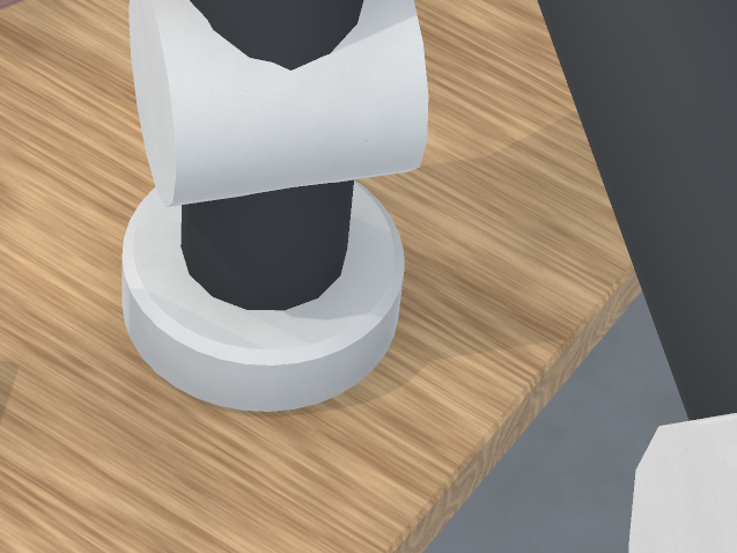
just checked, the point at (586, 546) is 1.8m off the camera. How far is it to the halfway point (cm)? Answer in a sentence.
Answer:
That comes to 90 cm.
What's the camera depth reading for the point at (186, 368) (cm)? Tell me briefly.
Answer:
Depth: 93.4 cm.
